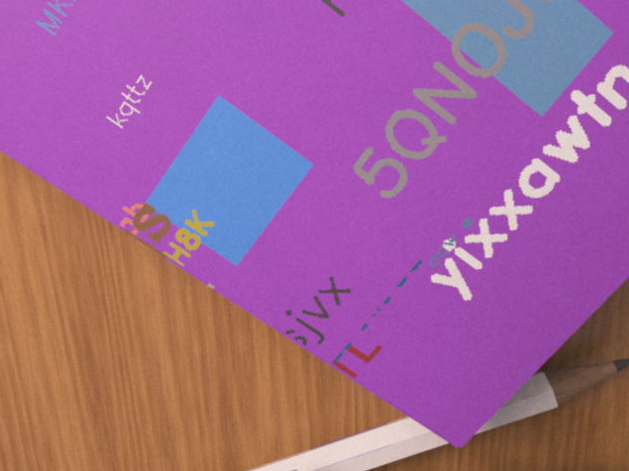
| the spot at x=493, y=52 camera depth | 10 centimetres |
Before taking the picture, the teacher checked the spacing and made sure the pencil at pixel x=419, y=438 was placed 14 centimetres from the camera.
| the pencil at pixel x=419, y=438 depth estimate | 14 centimetres |
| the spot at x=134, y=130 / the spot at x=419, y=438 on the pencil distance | 9 centimetres |
